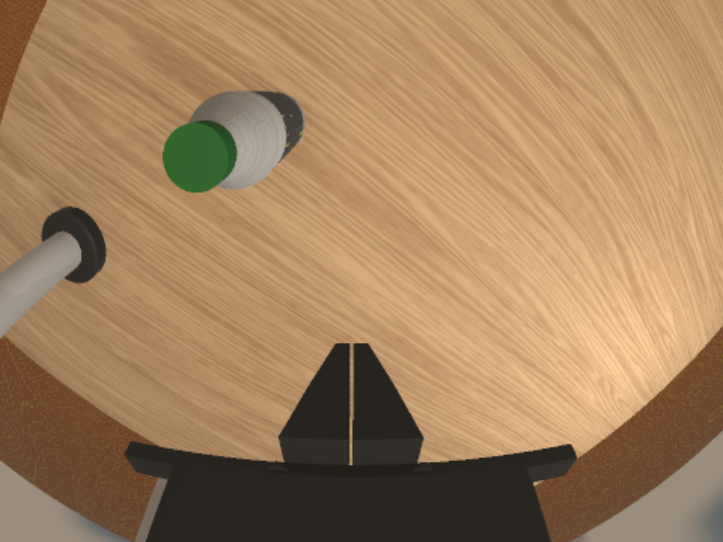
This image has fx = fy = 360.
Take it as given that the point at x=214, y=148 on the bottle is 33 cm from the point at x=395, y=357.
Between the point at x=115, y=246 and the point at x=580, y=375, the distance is 62 cm.
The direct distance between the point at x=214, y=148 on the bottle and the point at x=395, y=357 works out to 33 cm.
